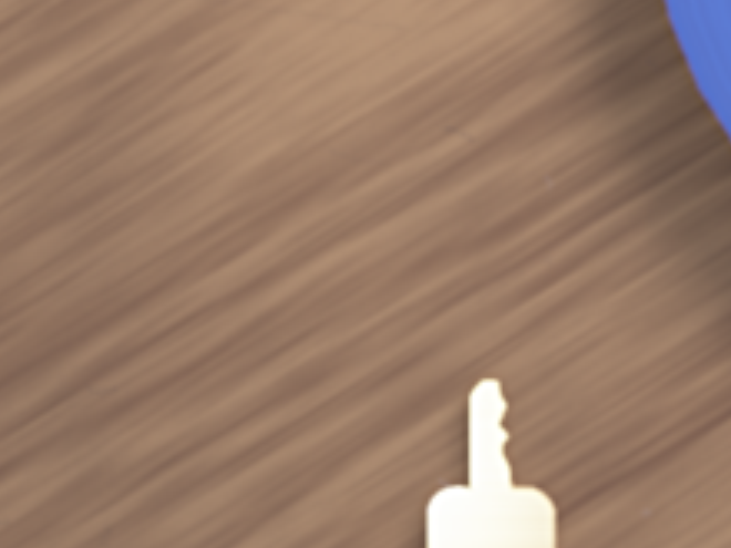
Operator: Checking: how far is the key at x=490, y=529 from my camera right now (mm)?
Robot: Approx. 316 mm.
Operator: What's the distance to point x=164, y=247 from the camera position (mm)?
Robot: Approx. 324 mm.
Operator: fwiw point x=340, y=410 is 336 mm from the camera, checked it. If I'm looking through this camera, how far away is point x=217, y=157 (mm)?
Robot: Approx. 341 mm.
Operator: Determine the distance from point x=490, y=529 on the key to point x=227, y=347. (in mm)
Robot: Approx. 70 mm.
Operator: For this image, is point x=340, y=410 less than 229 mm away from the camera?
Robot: No.
